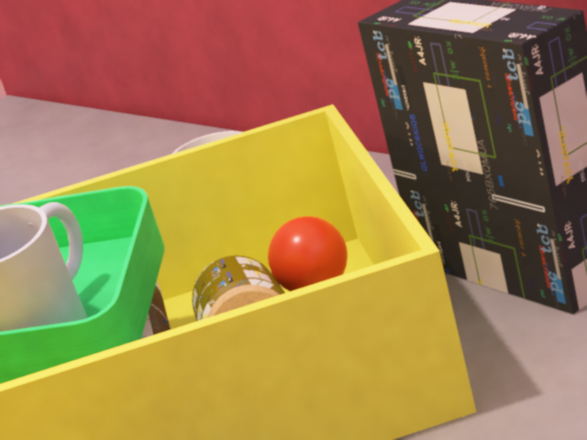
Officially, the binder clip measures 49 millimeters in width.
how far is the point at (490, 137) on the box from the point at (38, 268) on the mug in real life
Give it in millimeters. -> 320 millimeters
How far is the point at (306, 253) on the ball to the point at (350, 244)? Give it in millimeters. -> 201 millimeters
